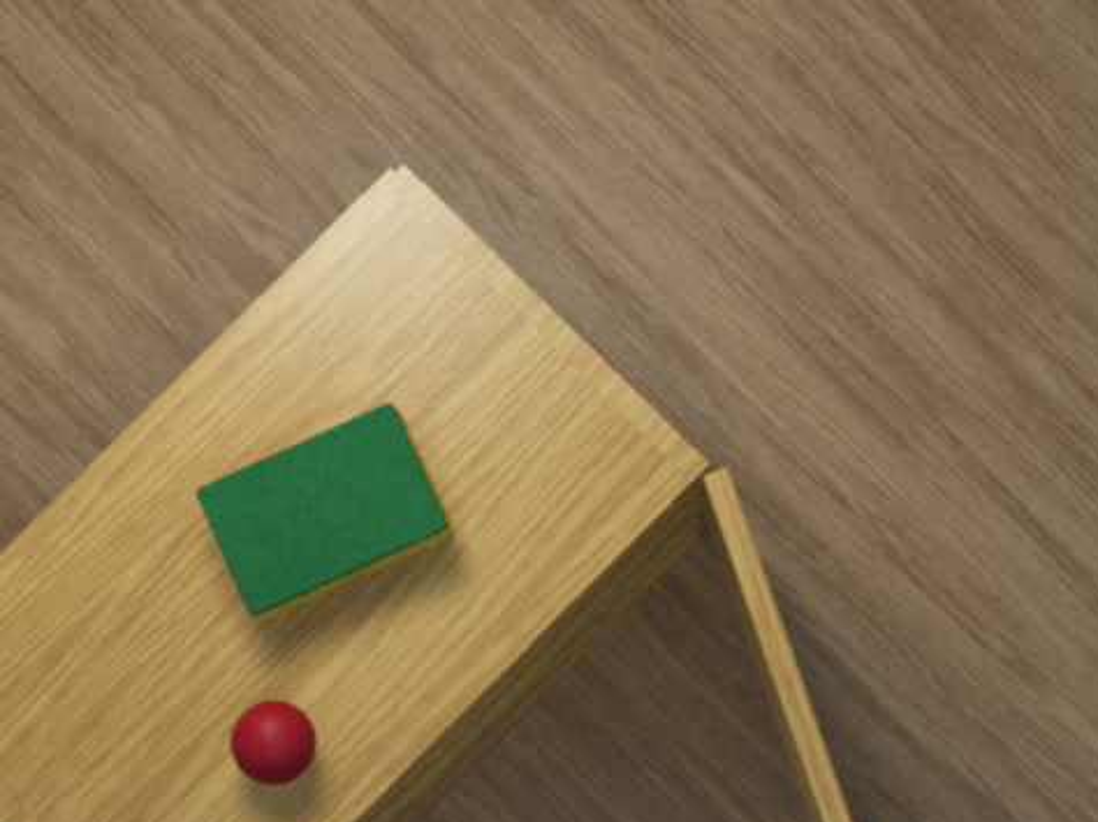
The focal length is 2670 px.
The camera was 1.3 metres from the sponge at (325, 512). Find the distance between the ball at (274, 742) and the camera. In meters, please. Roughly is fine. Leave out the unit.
1.3
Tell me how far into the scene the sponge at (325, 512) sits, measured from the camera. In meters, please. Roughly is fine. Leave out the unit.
1.3
